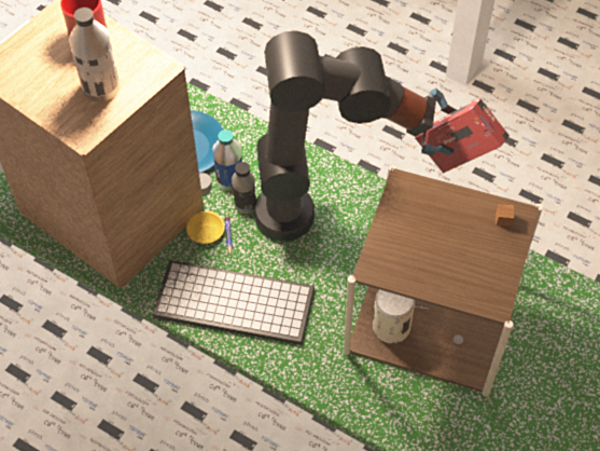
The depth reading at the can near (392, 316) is 2.02 meters.
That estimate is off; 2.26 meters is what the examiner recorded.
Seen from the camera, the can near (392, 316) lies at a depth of 2.26 meters.
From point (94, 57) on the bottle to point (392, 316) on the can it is 0.8 meters.
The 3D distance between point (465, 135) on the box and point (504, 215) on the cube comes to 0.25 meters.
